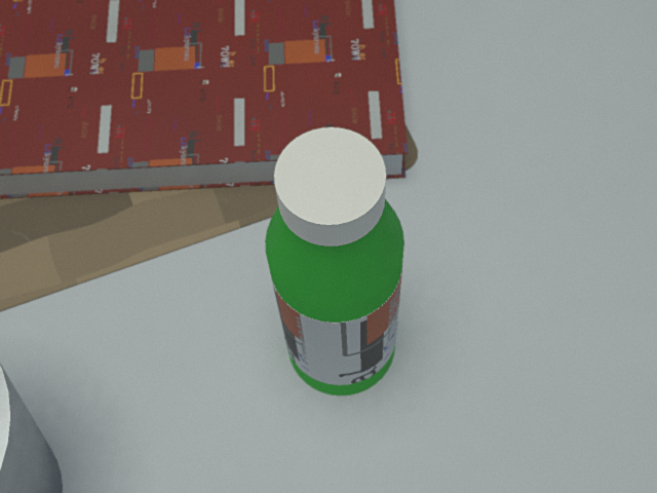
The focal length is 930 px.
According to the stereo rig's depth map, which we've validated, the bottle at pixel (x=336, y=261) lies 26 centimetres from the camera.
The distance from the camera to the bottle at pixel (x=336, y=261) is 26 centimetres.
